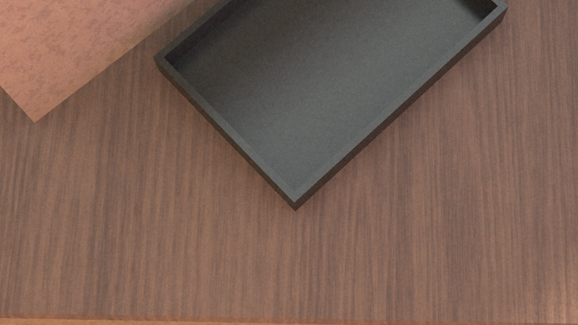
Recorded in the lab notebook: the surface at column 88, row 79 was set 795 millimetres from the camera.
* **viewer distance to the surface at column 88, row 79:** 795 millimetres.
